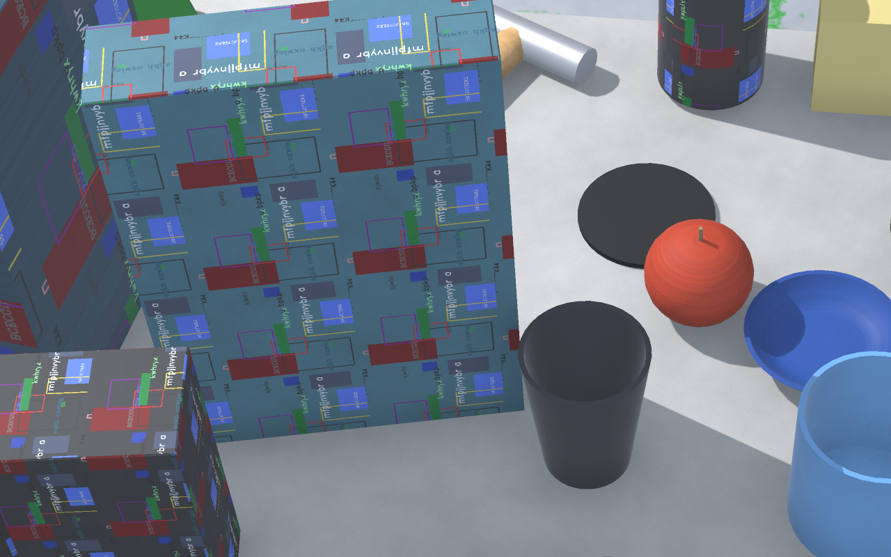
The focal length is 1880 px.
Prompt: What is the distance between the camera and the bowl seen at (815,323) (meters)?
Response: ~1.126 meters

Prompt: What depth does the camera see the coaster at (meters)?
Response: ~1.195 meters

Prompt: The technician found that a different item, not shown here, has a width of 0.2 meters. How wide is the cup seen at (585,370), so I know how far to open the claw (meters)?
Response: ~0.066 meters

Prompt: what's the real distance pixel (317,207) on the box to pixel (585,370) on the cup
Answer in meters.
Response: ~0.201 meters

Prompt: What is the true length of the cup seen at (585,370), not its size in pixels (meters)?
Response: ~0.107 meters

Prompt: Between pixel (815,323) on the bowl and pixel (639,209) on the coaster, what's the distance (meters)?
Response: ~0.139 meters

